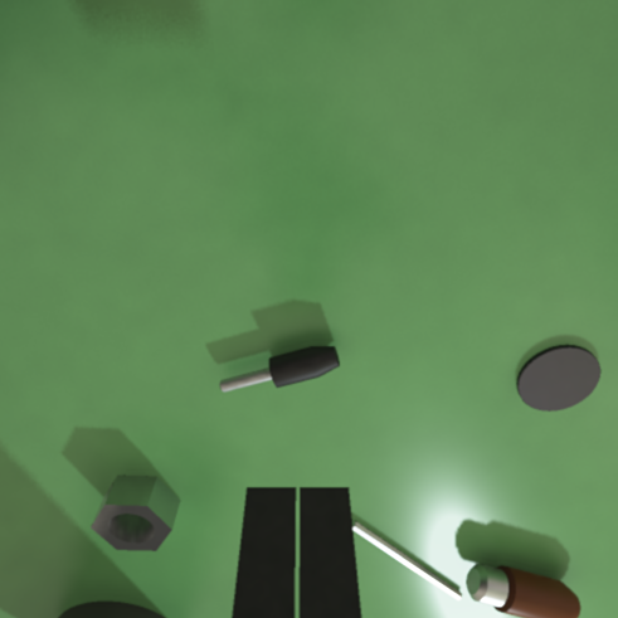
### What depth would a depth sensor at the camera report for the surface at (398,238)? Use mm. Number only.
141

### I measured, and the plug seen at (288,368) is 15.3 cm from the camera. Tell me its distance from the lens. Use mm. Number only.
153

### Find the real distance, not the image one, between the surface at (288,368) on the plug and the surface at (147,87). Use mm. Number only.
83

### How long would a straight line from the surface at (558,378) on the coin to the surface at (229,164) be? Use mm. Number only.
121

